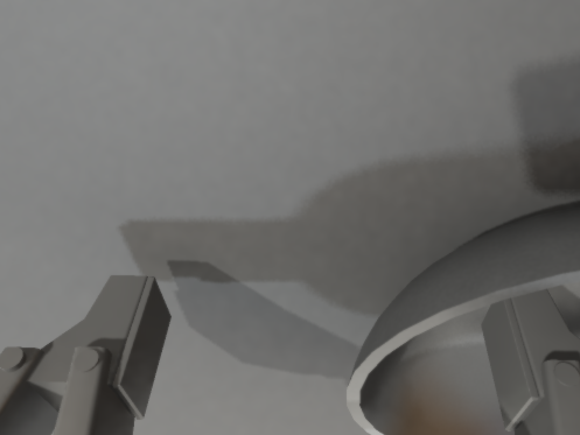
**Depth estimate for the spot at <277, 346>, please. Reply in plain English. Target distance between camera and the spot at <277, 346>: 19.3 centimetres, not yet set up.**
Depth: 16.4 centimetres.

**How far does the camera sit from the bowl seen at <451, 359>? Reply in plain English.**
The camera is 14.2 centimetres from the bowl seen at <451, 359>.

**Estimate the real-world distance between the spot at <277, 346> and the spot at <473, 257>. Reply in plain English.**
Straight line: 9.5 centimetres.

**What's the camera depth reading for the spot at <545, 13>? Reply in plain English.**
Roughly 7 centimetres from the viewpoint.

